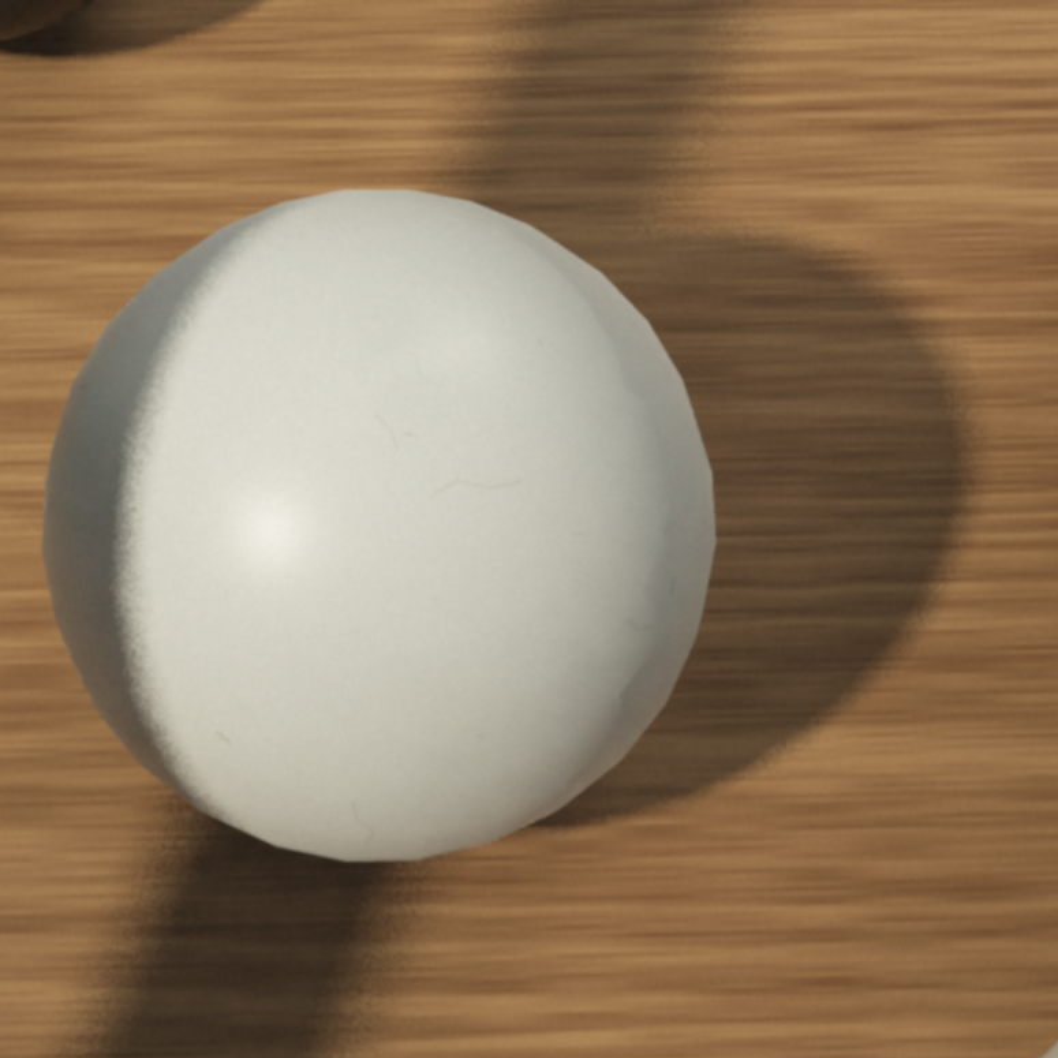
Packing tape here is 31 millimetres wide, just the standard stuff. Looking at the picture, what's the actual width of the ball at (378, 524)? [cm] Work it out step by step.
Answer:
Depth ≈ 24.1 cm
Endpoints: (49, 459), (706, 590)
Apparent size = √((706 - 49)² + (590 - 459)²) = 670 px
Focal length ≈ 2530 px
Real size = depth × apparent size / focal length = 24.1 × 670 / 2530 = 6.4 cm
